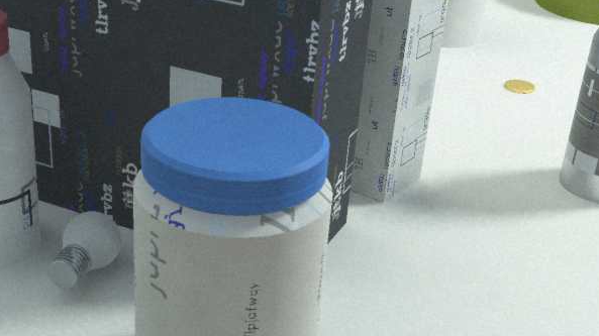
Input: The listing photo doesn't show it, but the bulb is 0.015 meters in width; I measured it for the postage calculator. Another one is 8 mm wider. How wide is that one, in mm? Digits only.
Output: 23
